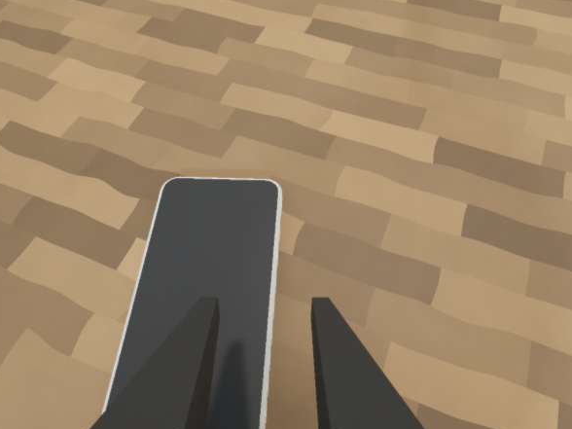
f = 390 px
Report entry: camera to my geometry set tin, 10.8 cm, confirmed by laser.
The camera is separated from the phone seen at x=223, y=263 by 19.9 cm.
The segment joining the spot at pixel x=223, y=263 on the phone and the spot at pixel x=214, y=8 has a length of 23.5 cm.
